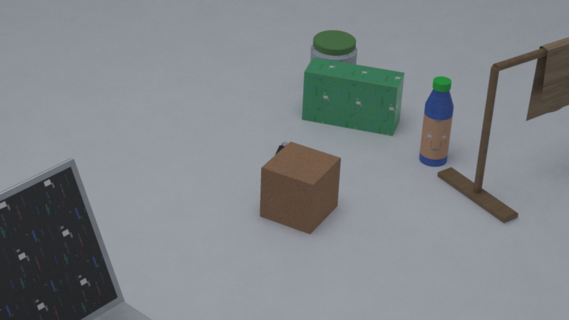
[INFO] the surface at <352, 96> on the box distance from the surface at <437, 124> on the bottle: 0.18 meters.
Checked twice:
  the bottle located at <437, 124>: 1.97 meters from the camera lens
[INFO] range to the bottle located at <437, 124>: 1.97 meters.
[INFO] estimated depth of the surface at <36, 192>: 1.57 meters.
